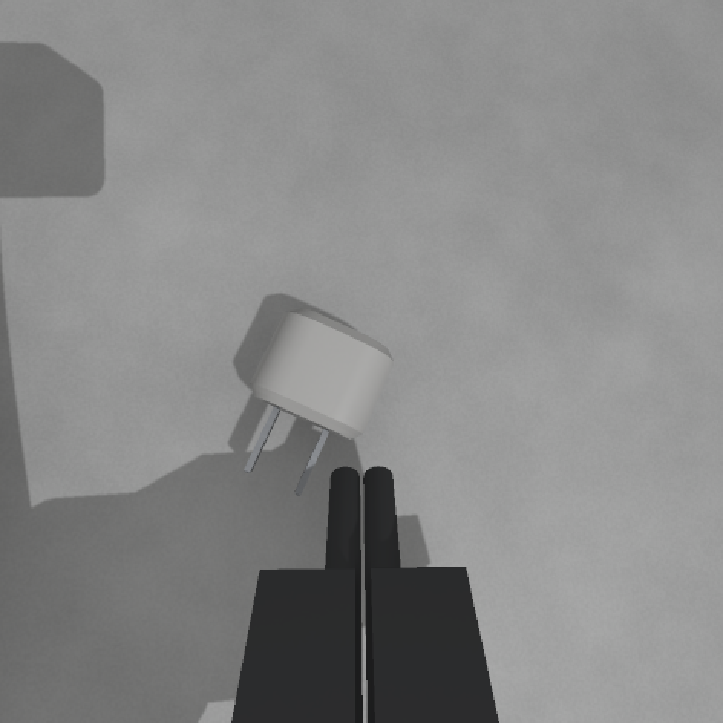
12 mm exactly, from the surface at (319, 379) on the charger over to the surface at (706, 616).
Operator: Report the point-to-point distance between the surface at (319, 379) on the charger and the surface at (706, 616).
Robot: I think there's been a mix-up: it looks like 12 cm, not 12 mm.
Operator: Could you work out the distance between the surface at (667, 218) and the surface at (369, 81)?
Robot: I'd say 9.4 cm.
